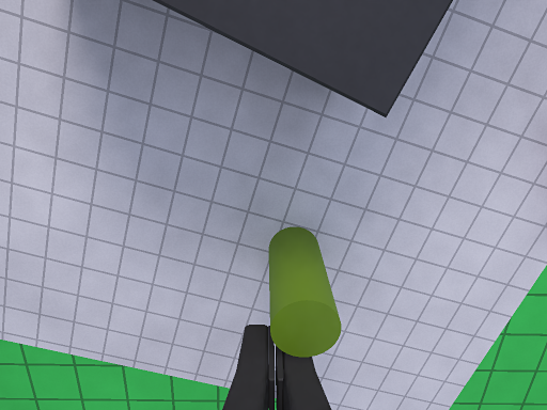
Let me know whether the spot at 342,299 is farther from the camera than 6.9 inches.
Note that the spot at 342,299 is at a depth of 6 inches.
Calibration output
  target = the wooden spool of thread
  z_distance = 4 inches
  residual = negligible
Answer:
no
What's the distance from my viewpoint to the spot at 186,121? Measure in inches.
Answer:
roughly 4.9 inches
